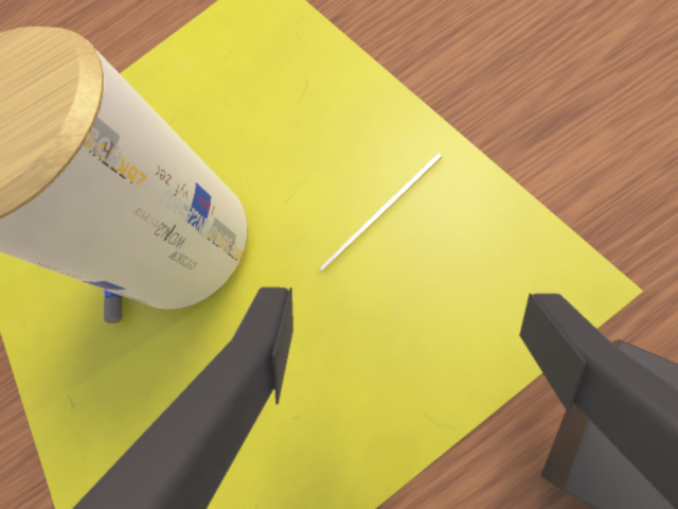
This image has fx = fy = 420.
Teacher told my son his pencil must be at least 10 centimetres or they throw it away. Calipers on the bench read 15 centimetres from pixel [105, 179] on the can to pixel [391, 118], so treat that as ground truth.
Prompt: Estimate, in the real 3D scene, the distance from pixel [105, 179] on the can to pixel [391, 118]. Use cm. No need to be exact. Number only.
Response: 15

